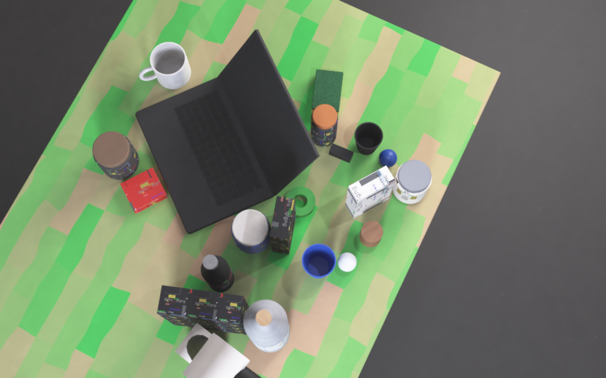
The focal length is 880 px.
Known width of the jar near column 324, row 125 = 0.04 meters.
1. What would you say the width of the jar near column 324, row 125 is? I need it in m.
0.04 meters
